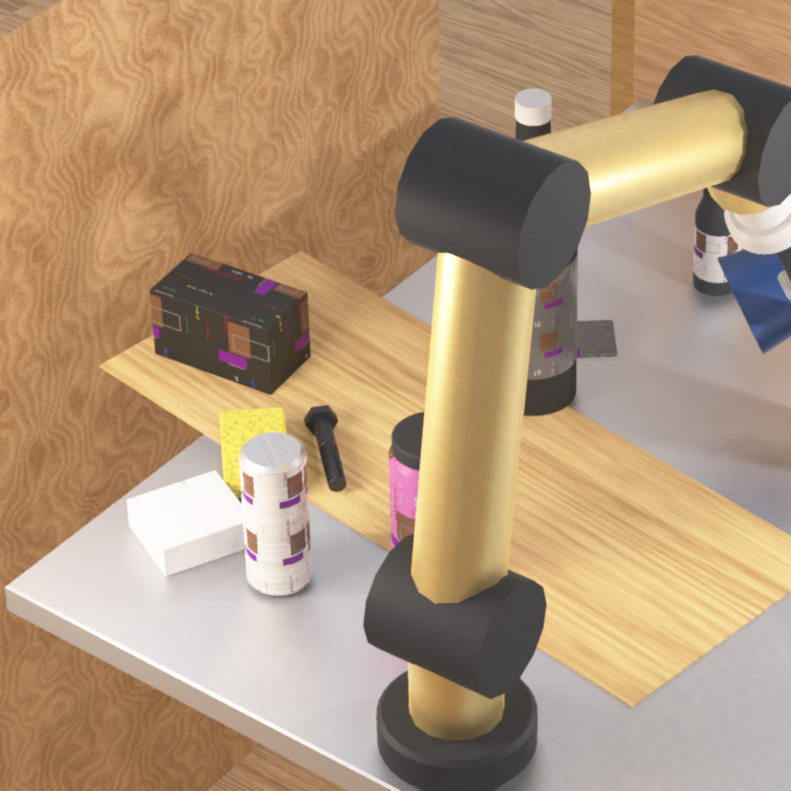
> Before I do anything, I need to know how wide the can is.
Approximately 0.05 meters
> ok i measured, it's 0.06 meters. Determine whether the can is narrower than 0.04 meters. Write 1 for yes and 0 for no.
0
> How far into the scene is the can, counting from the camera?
Approximately 3.14 meters
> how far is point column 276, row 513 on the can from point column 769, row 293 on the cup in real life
Approximately 0.54 meters
